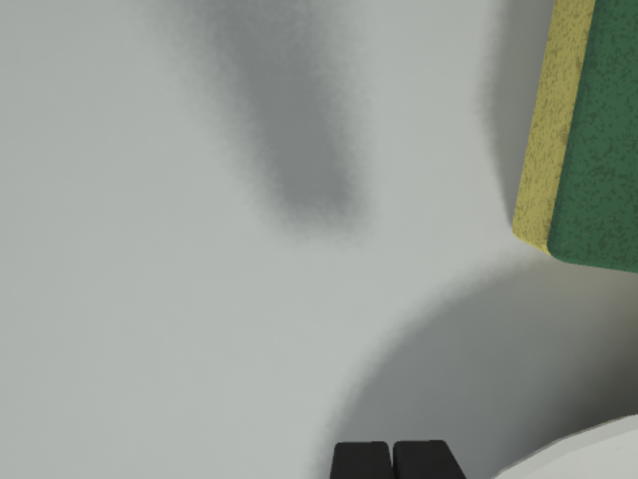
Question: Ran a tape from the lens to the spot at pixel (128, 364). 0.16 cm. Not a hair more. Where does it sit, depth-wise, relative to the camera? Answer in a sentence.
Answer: That 0.16 cm doesn't fit this picture. I'd estimate 0.156 metres.

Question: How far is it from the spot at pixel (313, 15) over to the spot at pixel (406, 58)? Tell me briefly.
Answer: Approximately 0.023 metres.

